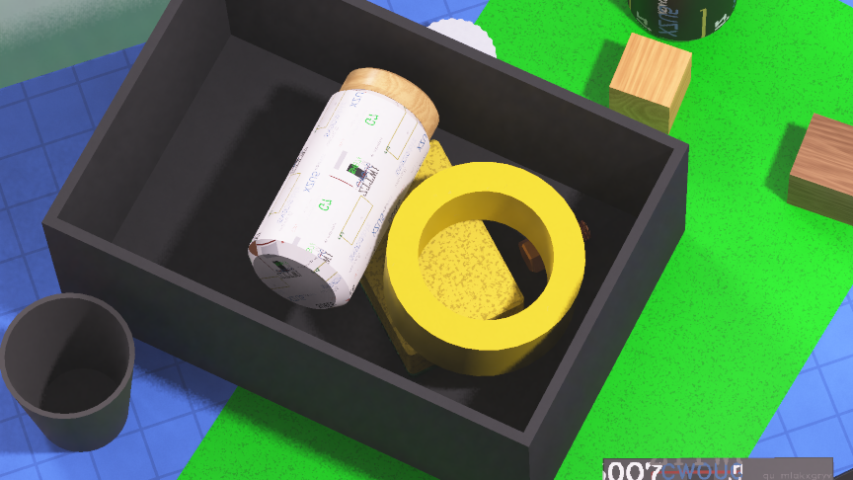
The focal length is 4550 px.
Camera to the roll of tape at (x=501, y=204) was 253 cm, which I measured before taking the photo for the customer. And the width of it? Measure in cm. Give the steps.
Distance = 253.0 cm (as stated)
Endpoints: (386, 256), (582, 282)
Size in the image = √((582 − 386)² + (282 − 256)²) = 198 px
Physical size = distance × size in the image / focal length = 253.0 × 198 / 4550 = 11.0 cm
